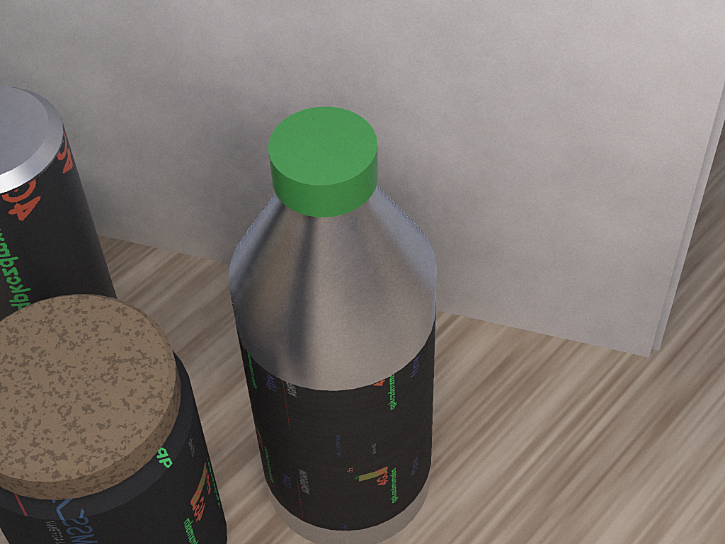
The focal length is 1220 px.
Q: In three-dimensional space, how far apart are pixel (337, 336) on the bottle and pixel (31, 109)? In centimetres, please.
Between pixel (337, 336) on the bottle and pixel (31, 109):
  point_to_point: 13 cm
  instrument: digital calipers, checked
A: Straight-line distance, pixel (337, 336) on the bottle to pixel (31, 109): 13 cm.
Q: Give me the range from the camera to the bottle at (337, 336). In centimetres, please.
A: The range from the camera to the bottle at (337, 336) is 32.2 cm.
